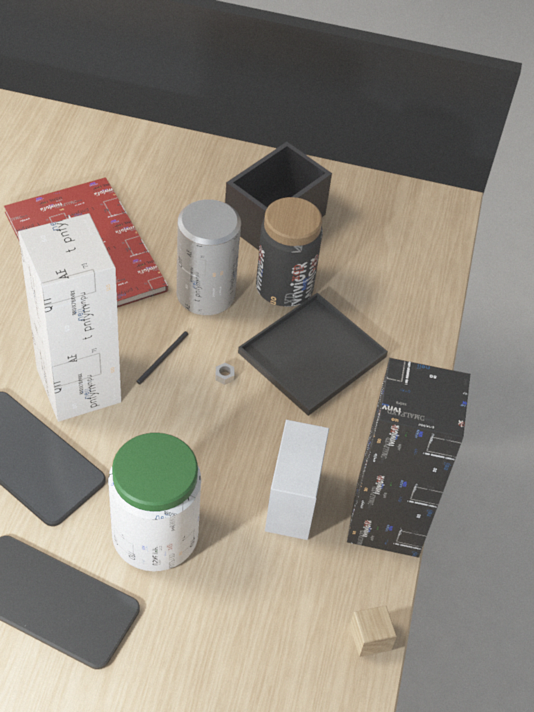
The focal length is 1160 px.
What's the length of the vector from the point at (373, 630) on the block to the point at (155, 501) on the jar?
230 mm
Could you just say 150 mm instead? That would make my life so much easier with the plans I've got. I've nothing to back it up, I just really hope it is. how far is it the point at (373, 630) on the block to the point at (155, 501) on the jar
230 mm
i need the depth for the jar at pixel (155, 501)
1002 mm
